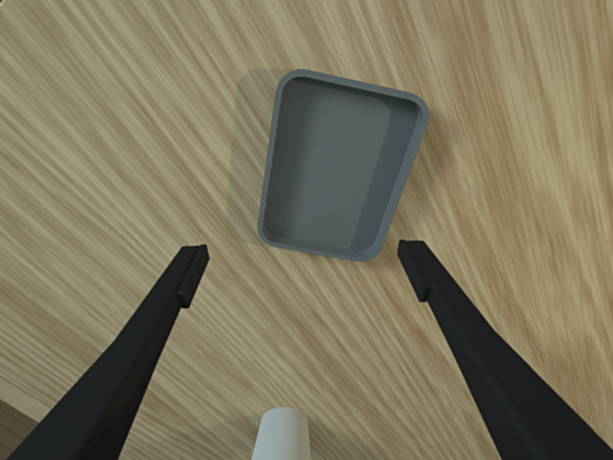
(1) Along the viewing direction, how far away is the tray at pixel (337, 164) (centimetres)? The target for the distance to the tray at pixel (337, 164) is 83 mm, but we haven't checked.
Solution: 21.4cm
